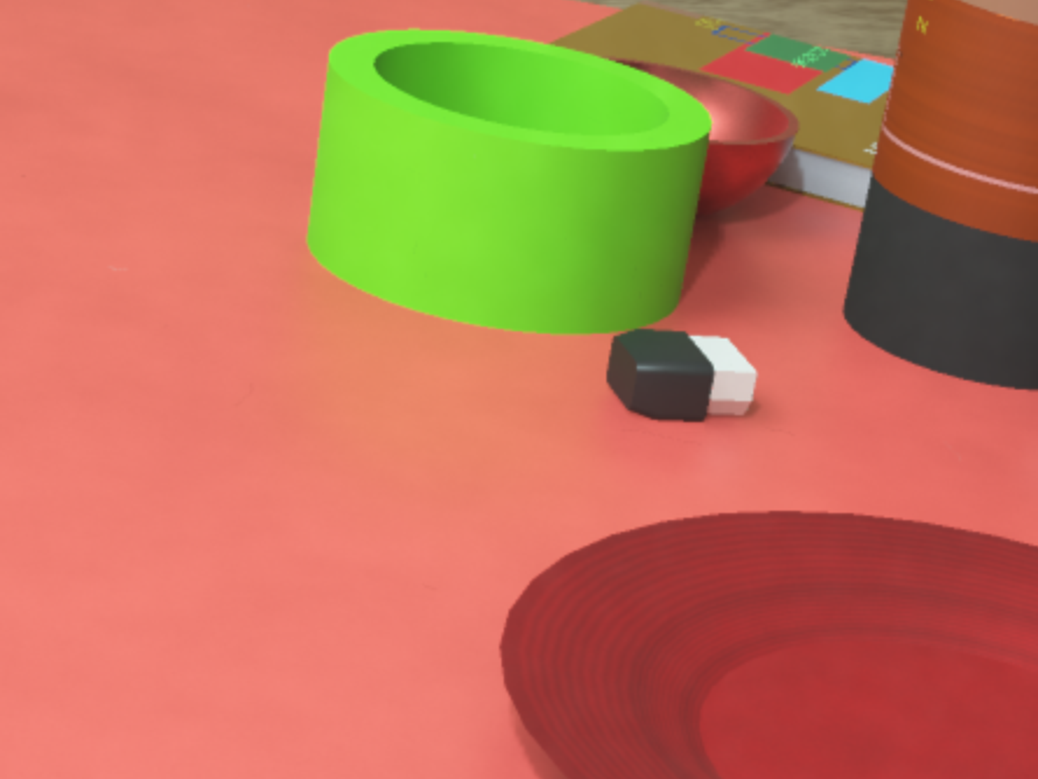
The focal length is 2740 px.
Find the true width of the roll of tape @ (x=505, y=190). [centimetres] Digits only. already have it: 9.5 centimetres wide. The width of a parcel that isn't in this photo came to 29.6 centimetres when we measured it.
9.5

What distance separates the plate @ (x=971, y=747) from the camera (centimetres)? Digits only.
51.6

